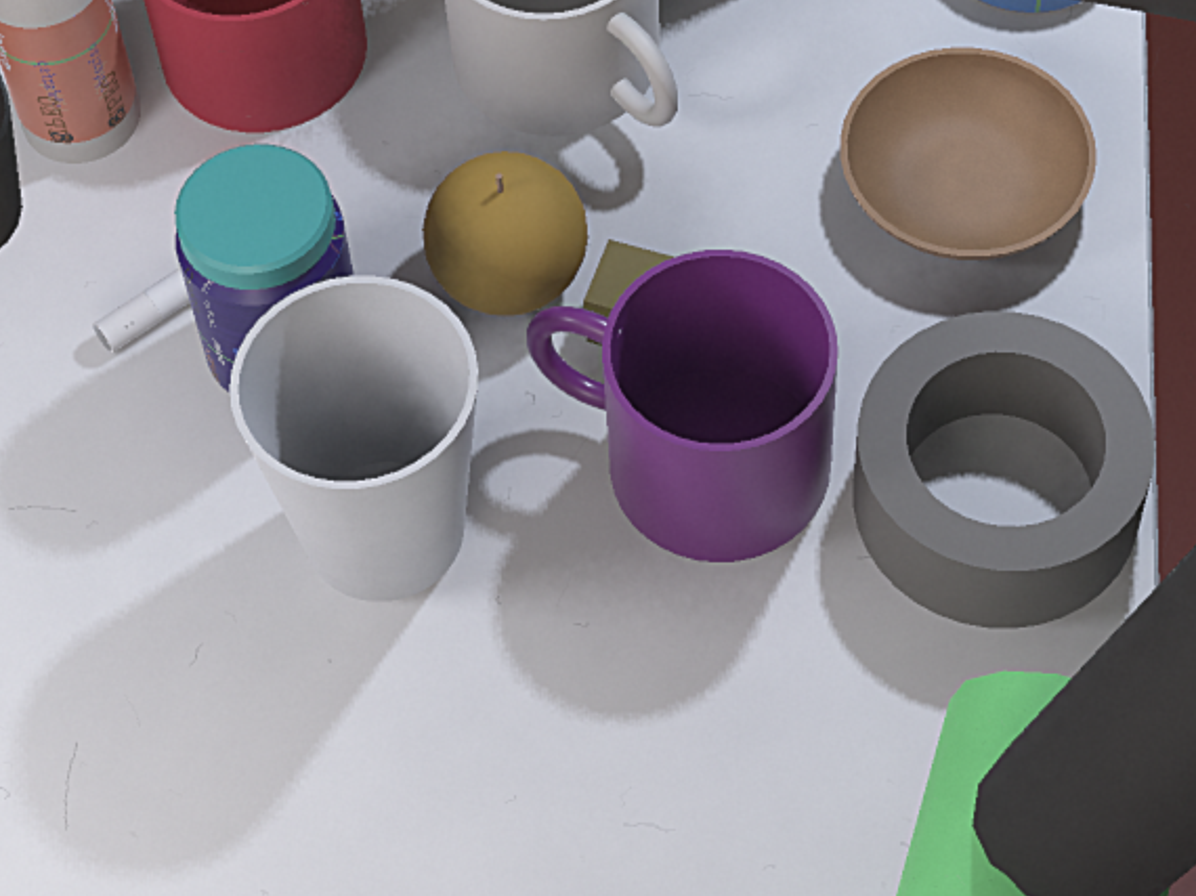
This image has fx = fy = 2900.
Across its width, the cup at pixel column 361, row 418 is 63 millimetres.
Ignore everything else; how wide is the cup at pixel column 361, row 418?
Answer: 63 millimetres
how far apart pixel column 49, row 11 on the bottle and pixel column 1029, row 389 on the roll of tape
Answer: 310 millimetres
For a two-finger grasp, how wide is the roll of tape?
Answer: 82 millimetres
